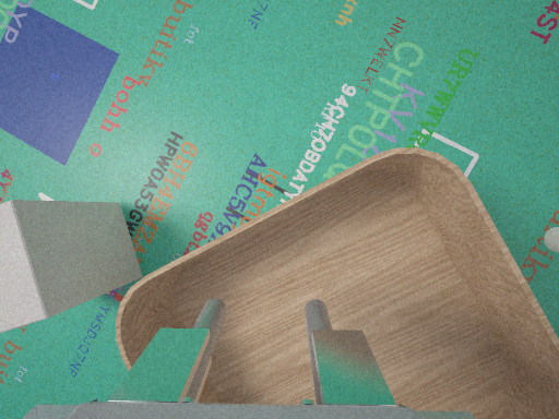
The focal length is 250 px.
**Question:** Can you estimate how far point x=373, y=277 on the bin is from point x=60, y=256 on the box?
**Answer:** 241 mm

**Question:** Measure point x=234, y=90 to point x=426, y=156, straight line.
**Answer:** 174 mm

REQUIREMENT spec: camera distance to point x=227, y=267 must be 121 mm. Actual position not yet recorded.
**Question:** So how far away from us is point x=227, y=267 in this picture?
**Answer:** 230 mm

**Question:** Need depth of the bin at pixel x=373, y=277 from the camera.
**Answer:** 217 mm

